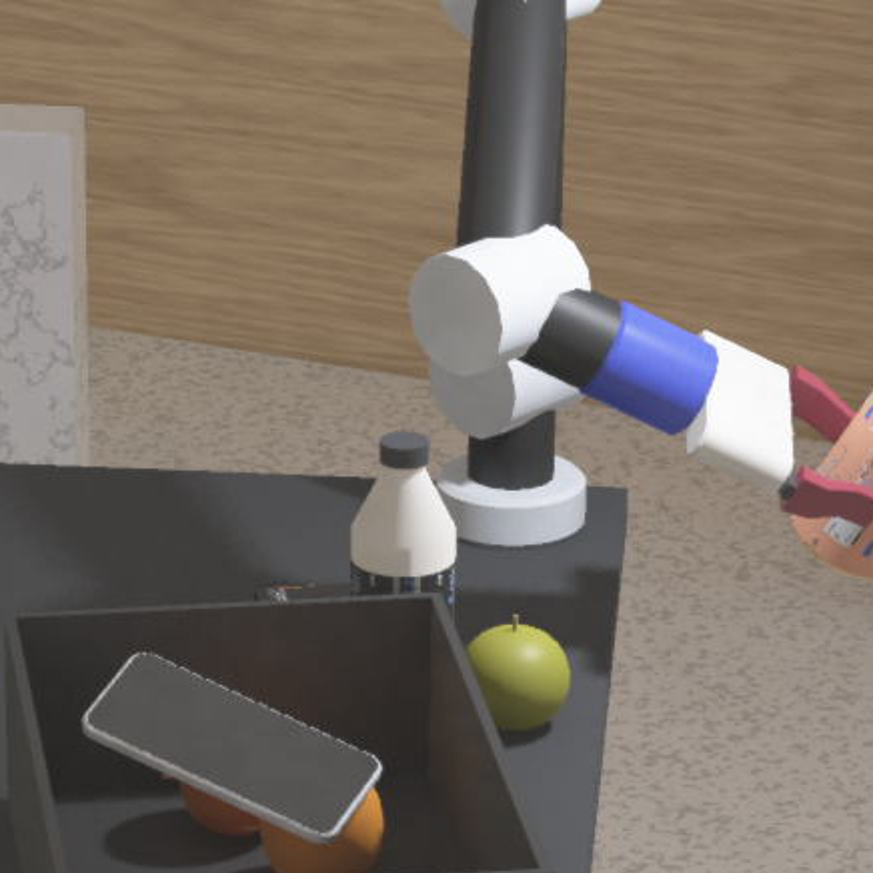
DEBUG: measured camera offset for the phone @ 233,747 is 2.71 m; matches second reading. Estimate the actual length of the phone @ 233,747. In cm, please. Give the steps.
Distance from the camera = 271.0 cm (given)
Endpoints: (106, 688), (356, 805)
Apparent size = sqrt((356 - 106)^2 + (805 - 688)^2) = 276 px
Focal length: about 5020 px
Real size = distance from the camera * apparent size / focal length = 271.0 * 276 / 5020 = 14.9 cm
